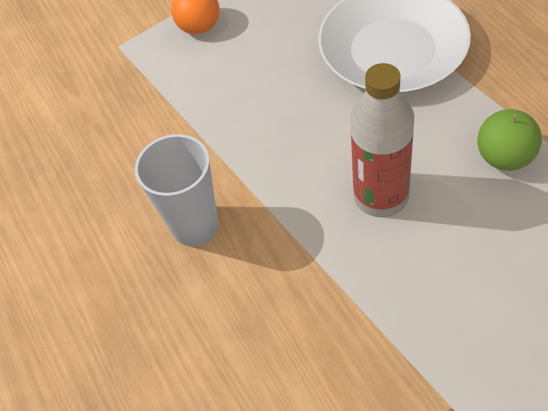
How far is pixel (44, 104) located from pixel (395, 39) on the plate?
roughly 17 inches
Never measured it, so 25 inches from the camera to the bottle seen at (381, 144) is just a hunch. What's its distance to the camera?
Roughly 26.9 inches.
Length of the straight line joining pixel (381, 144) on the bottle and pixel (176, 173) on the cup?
approx 8.5 inches
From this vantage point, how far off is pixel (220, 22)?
Roughly 38.2 inches.
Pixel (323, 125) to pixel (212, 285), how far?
I'd say 9 inches.
